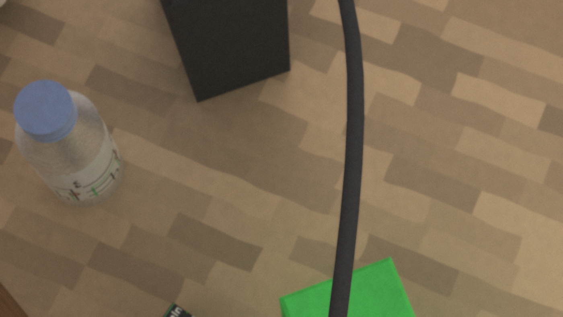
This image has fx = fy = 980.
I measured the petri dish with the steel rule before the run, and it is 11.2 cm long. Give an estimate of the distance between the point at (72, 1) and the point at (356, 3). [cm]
~18.4 centimetres
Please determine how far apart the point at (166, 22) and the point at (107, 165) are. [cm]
~11.9 centimetres
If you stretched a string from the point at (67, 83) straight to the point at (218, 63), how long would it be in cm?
~11 centimetres
